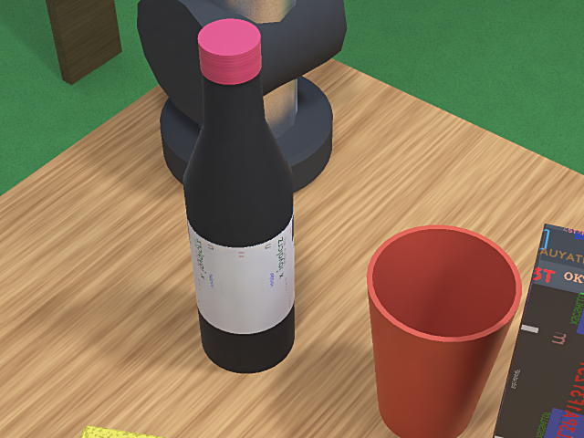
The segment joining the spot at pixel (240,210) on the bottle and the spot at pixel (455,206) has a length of 0.248 m.
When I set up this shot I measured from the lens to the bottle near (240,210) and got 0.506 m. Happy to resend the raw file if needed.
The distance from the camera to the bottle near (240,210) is 0.506 m.
